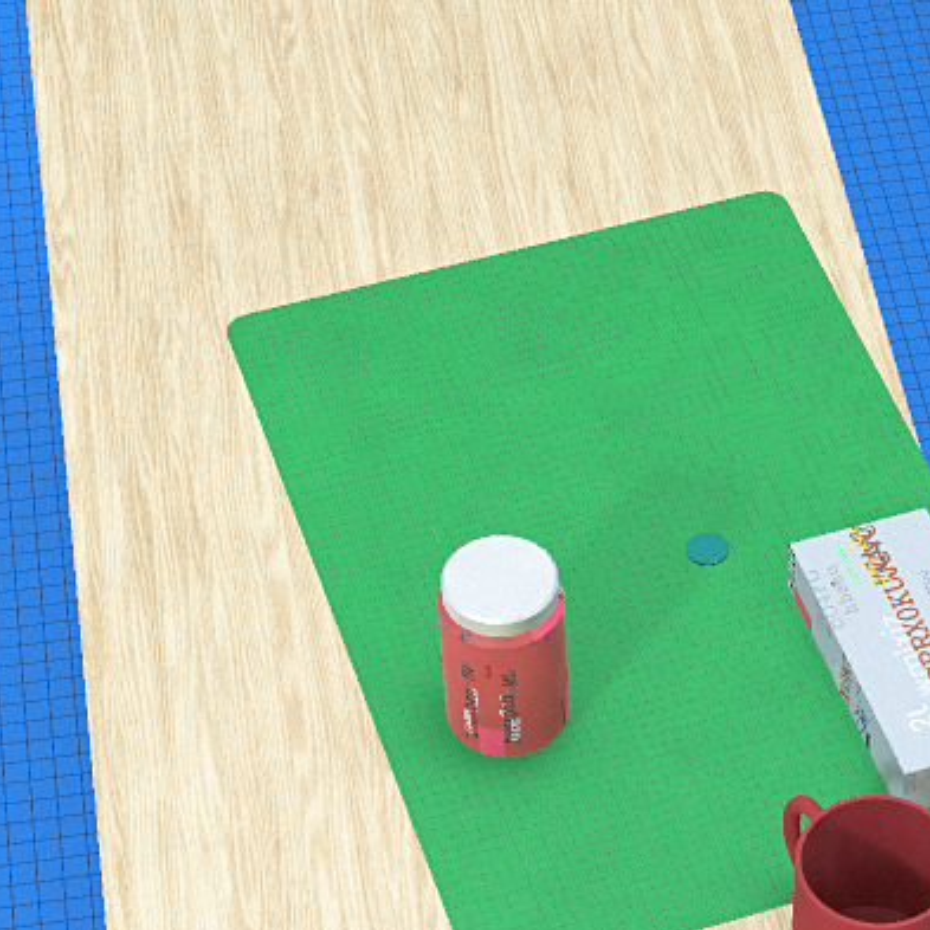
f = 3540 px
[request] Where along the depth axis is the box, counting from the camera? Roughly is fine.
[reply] 7 ft.
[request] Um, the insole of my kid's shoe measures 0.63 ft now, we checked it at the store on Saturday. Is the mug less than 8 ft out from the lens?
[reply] Yes.
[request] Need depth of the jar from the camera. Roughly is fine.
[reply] 6 ft.
